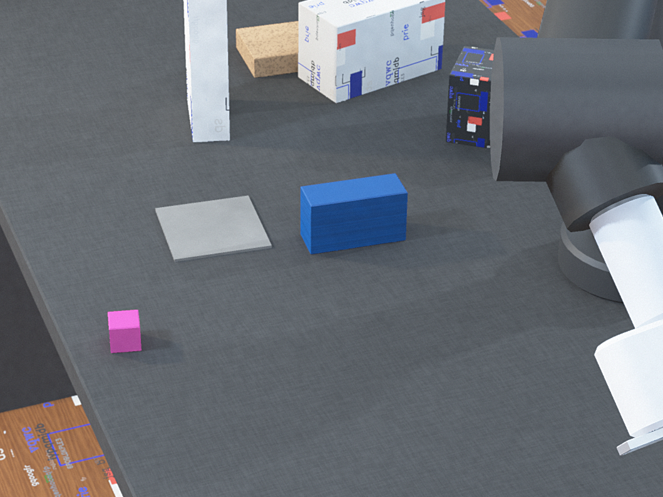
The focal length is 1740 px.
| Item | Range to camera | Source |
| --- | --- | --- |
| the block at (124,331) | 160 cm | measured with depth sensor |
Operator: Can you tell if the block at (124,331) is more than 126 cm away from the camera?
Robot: yes
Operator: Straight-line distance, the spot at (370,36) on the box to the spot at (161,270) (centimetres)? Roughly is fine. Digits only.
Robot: 44
